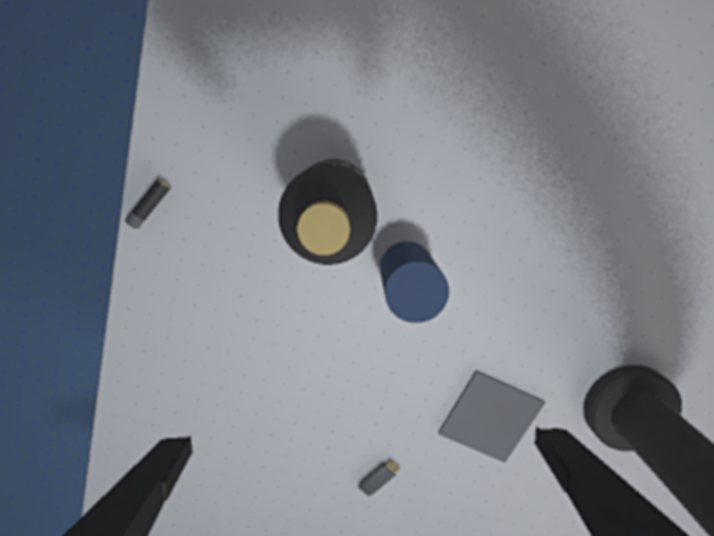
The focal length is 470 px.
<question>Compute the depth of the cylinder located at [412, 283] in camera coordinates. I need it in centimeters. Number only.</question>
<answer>37</answer>
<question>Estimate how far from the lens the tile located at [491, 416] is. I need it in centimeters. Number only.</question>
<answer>48.3</answer>
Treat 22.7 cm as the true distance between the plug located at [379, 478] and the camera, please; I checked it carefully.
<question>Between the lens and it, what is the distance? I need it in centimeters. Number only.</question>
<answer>22.7</answer>
